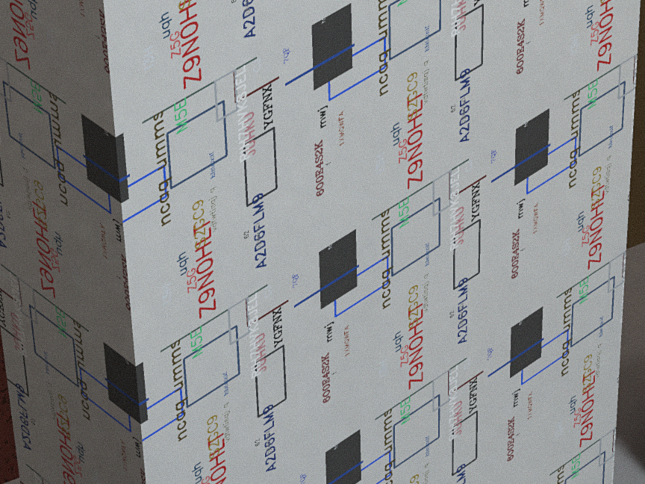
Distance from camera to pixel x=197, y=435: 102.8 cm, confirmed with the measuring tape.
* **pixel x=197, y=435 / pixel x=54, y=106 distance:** 14.6 cm
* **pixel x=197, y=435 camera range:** 102.8 cm
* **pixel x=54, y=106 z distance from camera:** 94.2 cm
